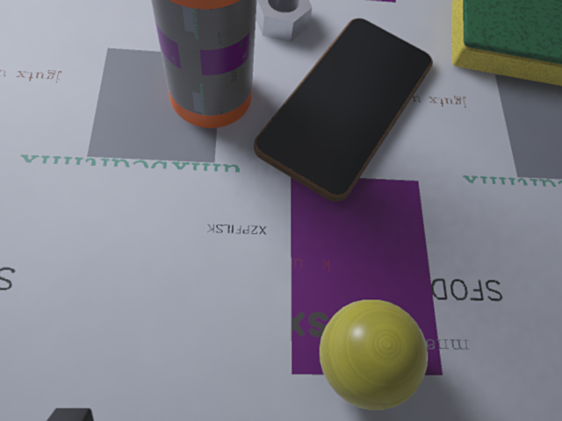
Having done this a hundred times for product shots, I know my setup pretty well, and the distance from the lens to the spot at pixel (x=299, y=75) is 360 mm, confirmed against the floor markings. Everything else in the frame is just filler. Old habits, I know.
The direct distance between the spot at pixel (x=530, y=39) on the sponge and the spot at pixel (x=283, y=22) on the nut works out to 179 mm.
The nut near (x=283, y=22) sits 356 mm from the camera.
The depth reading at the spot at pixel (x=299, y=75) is 360 mm.
